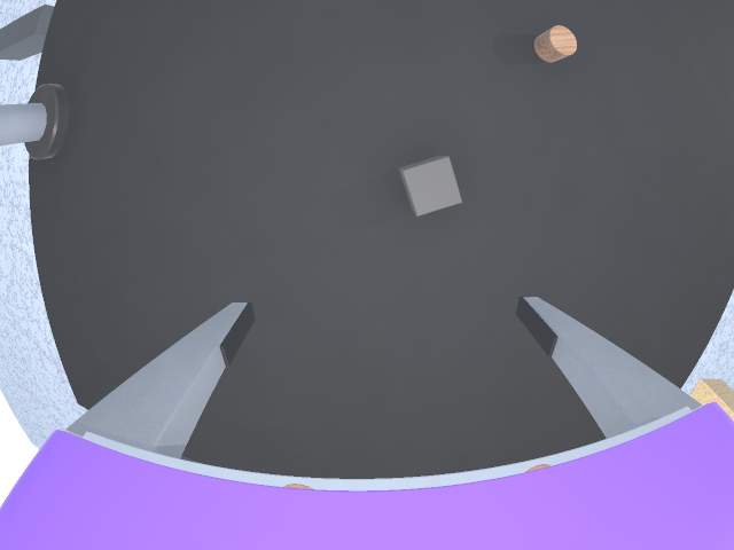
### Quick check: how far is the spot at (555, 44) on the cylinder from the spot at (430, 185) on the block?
about 155 mm

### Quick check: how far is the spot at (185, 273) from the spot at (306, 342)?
about 136 mm

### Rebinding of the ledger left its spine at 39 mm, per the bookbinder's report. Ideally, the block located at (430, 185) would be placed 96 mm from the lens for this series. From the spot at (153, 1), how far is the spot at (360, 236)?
about 312 mm

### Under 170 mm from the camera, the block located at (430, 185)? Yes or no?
no

